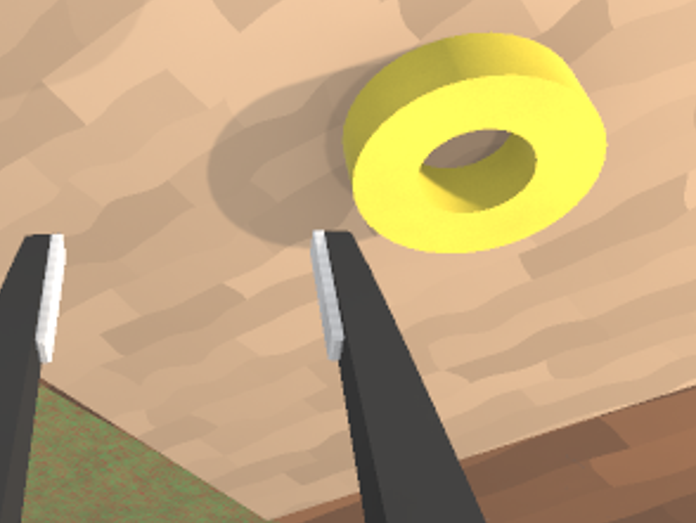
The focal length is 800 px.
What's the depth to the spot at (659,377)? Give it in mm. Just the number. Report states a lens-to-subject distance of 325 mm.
325

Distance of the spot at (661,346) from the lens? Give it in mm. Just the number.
310

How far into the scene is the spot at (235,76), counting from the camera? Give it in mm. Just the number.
194

